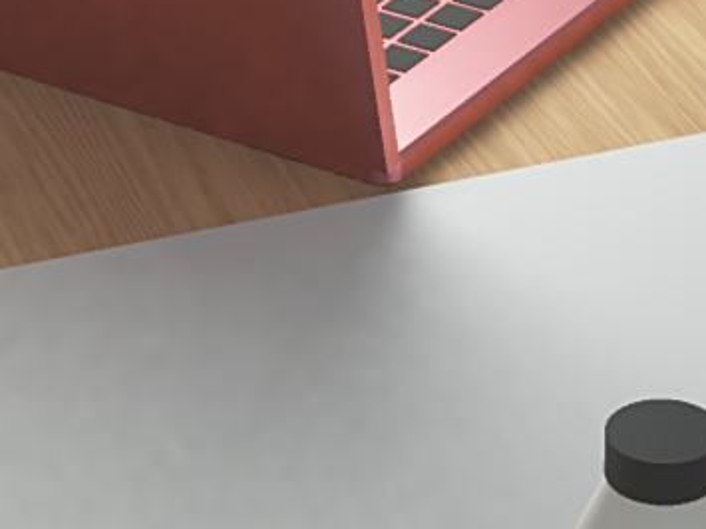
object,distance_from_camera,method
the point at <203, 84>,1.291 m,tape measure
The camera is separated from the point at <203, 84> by 1.291 m.
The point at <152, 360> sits 1.181 m from the camera.
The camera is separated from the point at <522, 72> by 1.329 m.
